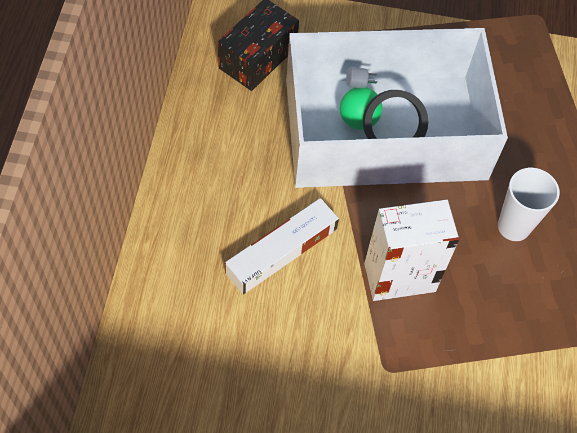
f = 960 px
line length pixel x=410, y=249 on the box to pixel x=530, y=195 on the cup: 27 centimeters.
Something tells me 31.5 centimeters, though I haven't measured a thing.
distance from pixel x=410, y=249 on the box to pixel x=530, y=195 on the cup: 27 centimeters.
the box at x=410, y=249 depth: 123.9 centimeters.
